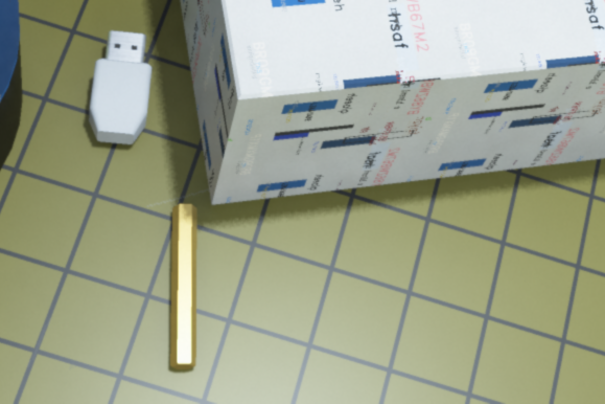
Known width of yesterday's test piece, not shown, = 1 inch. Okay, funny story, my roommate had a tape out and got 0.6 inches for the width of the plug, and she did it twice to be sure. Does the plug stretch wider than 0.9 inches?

no

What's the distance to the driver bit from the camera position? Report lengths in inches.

That's 15.7 inches.

